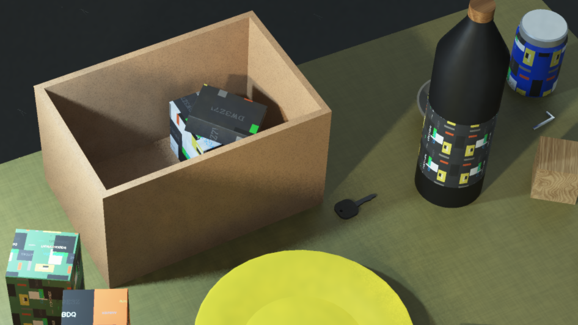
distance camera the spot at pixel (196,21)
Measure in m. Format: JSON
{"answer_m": 3.06}
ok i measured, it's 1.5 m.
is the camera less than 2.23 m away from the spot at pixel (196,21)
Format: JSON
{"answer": true}
